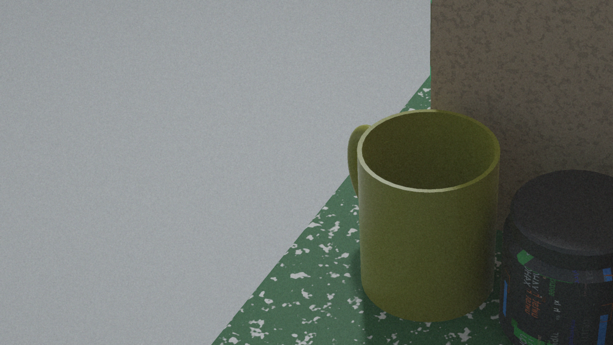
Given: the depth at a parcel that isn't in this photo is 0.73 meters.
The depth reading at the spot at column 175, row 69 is 2.483 meters.
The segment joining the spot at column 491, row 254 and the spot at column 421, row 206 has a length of 0.08 meters.
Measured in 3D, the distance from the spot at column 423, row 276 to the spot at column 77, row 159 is 1.525 meters.
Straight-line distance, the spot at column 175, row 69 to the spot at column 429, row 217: 1.747 meters.
